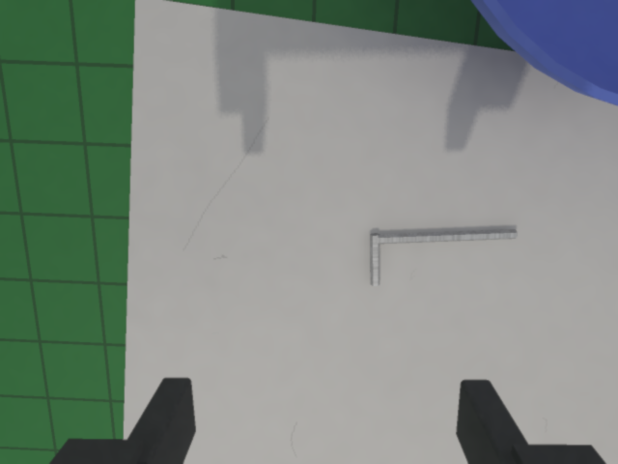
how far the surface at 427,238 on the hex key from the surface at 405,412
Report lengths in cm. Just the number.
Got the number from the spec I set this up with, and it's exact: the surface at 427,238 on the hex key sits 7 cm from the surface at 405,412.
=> 7
